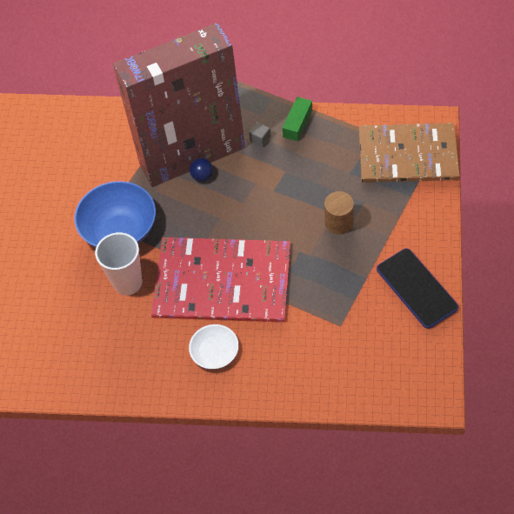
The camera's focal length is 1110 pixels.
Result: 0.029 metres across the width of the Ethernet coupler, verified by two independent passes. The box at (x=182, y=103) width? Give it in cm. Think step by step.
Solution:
Depth ≈ 189.4 cm
Edge pixels: (129, 126), (237, 84)
Size in the image = √((237 - 129)² + (126 - 84)²) = 116 px
Actual size = depth × size in the image / focal length = 189.4 × 116 / 1110 = 19.8 cm
